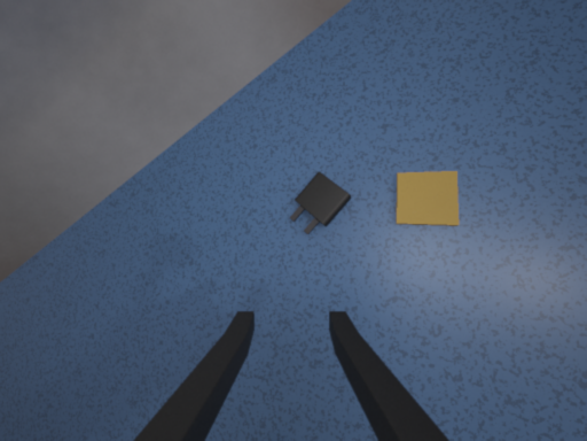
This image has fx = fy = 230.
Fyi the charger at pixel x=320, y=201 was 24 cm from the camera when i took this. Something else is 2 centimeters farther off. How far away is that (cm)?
It works out to 26 centimeters.
